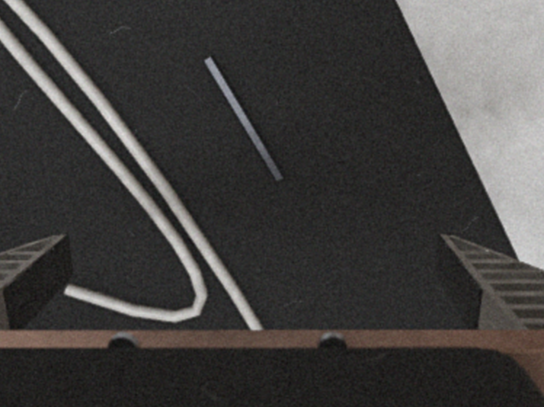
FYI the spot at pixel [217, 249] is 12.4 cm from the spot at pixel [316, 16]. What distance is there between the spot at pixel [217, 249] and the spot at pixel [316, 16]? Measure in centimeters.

12.4 cm, as you mentioned.

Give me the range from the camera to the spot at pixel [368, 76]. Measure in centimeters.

The depth is 20.2 cm.

